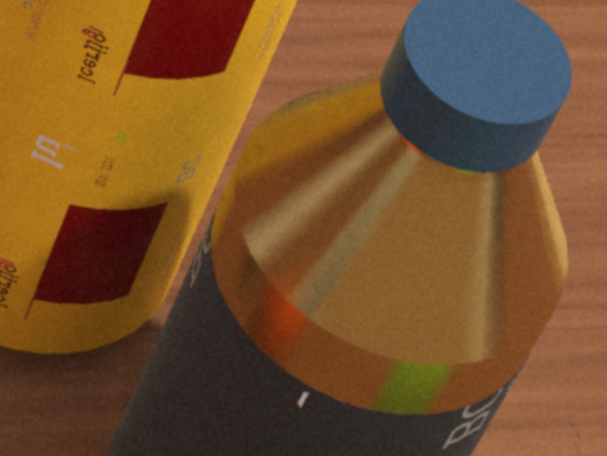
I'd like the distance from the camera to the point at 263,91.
79.9 cm
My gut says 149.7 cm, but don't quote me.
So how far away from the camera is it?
79.9 cm
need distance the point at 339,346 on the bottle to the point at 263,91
18.3 cm
